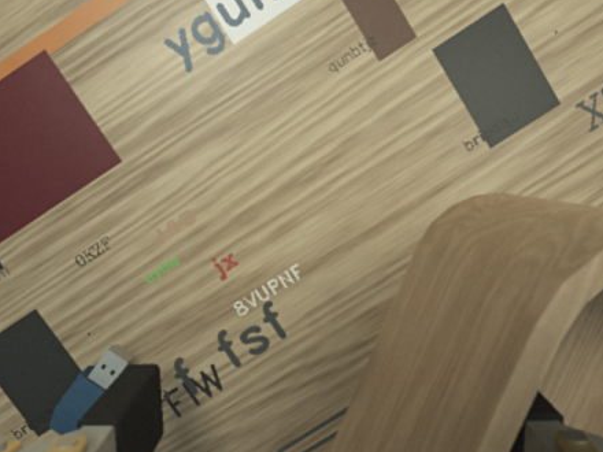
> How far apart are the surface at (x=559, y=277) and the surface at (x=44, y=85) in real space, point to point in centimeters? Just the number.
16
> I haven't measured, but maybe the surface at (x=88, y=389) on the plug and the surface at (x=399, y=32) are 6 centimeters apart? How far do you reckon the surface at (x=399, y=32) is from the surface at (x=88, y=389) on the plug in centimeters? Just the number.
15.5
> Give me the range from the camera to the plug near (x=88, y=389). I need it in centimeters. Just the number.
17
